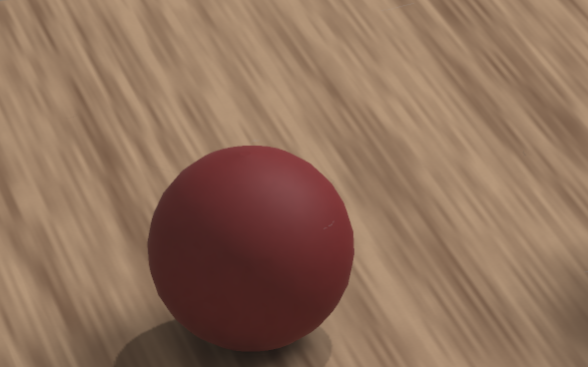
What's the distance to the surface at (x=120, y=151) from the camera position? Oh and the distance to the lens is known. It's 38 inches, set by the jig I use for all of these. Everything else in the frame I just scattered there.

38 inches.

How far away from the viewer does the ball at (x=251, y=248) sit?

About 32.3 inches.

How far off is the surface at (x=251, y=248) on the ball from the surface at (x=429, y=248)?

About 3.5 inches.

